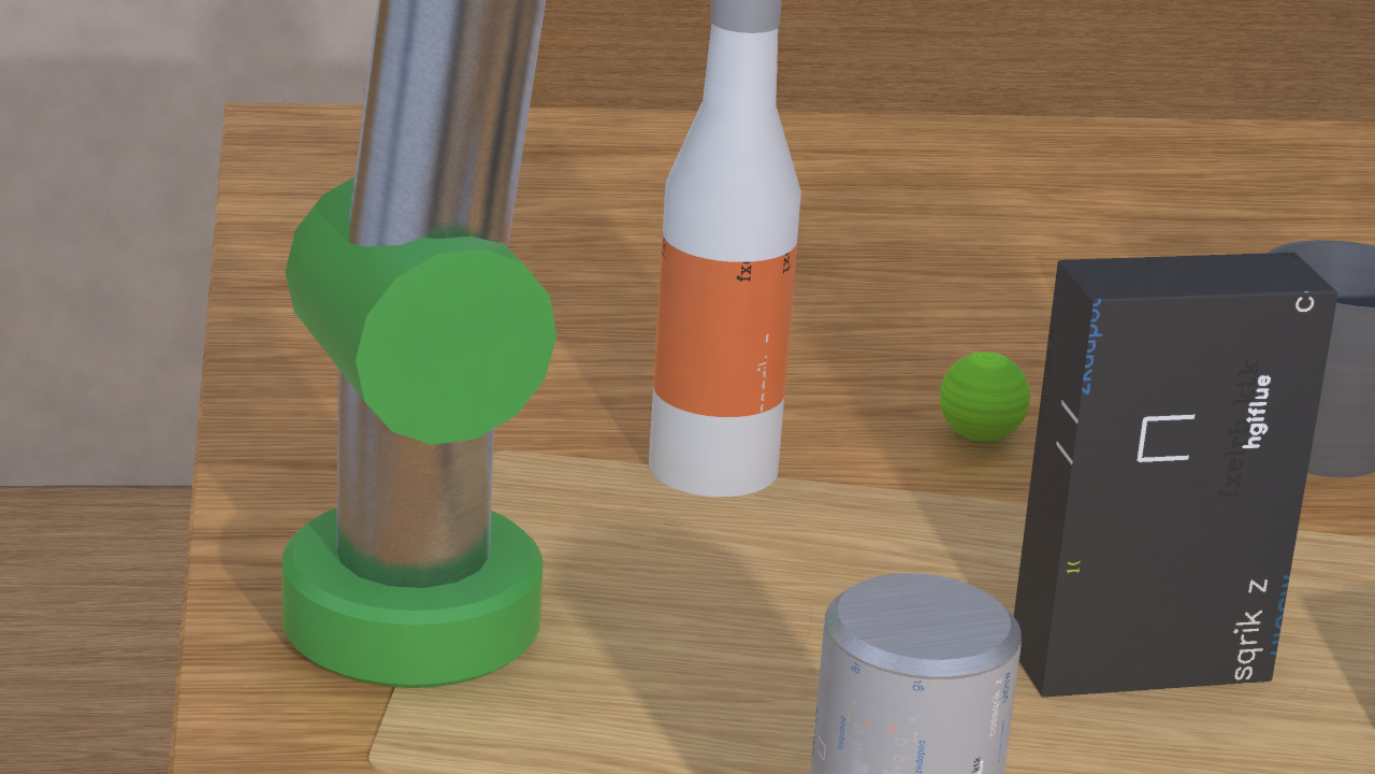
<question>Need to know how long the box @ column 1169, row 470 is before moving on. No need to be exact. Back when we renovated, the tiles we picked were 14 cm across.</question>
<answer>18 cm</answer>
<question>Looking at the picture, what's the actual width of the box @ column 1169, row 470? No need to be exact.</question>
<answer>11 cm</answer>
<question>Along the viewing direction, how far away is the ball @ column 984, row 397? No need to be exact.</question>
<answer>132 cm</answer>
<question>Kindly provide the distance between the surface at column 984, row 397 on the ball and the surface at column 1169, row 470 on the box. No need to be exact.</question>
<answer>23 cm</answer>
